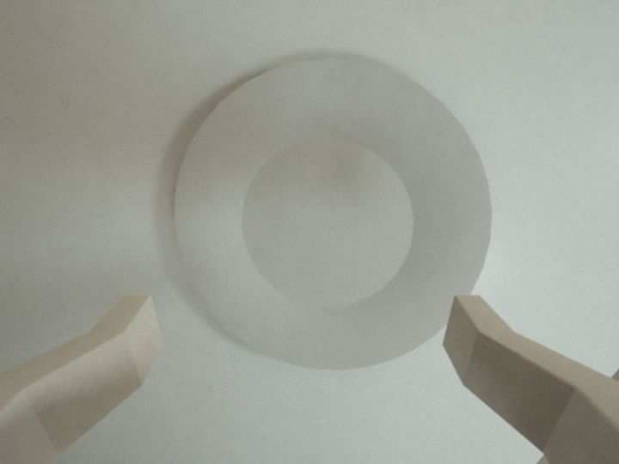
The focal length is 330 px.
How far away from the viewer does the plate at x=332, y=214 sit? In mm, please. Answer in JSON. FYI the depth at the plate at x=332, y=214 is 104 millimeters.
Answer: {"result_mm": 104}
